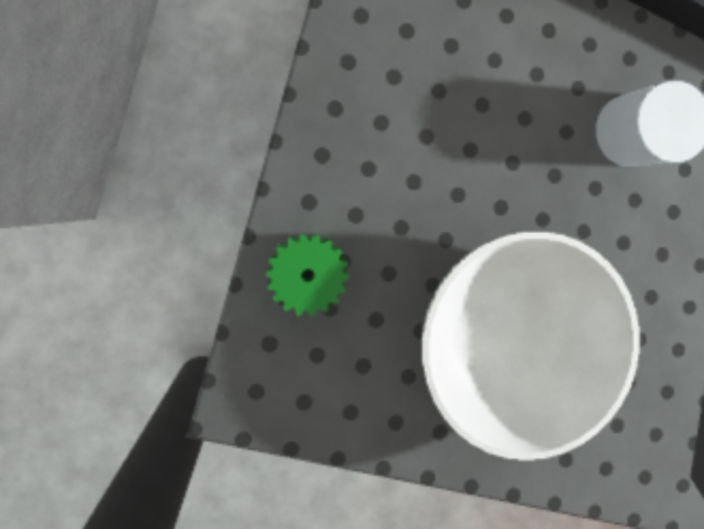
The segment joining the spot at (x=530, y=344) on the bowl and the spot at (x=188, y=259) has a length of 1.01 meters.
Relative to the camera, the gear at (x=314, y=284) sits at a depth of 0.29 meters.
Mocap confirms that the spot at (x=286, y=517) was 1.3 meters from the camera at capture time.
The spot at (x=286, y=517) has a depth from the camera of 1.3 meters.
